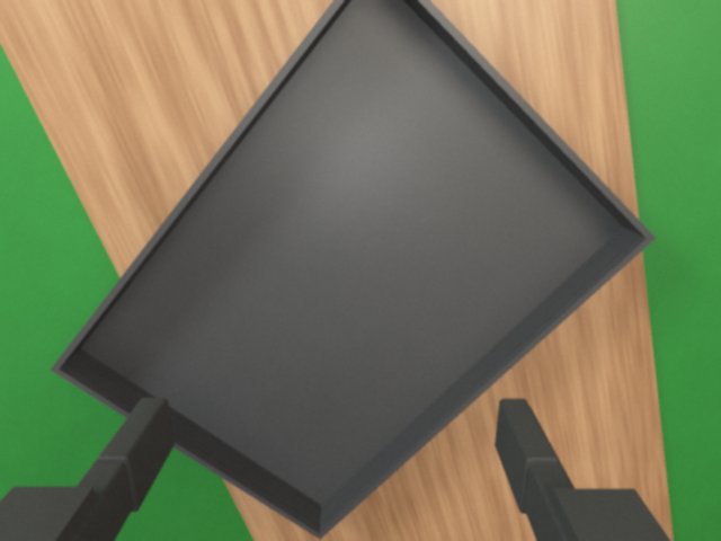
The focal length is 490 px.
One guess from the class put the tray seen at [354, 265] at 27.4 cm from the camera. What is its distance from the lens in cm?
24.6

